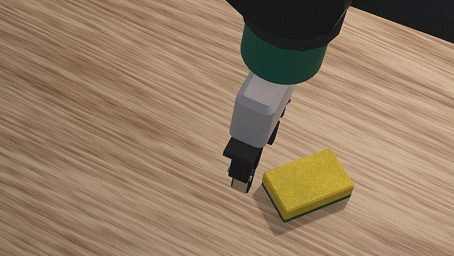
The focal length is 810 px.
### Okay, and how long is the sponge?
9.4 cm

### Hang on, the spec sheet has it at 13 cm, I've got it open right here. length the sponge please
13 cm

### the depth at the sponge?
128.8 cm

